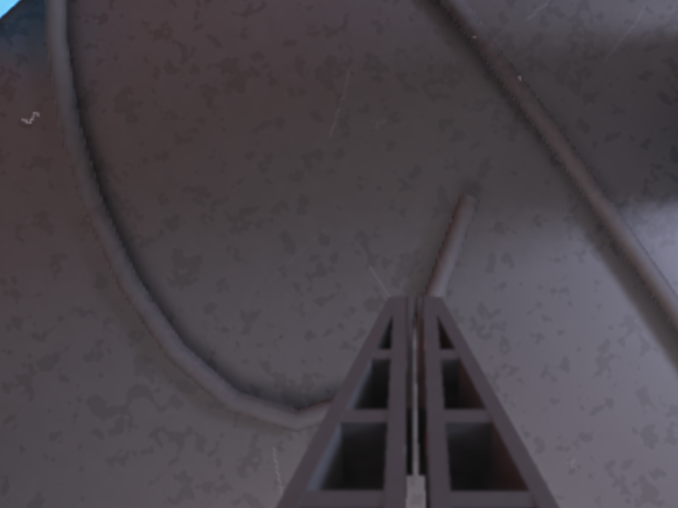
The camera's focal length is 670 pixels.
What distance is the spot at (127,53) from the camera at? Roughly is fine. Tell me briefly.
Depth: 22 cm.
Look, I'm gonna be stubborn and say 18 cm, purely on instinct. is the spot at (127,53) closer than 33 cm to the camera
Yes.
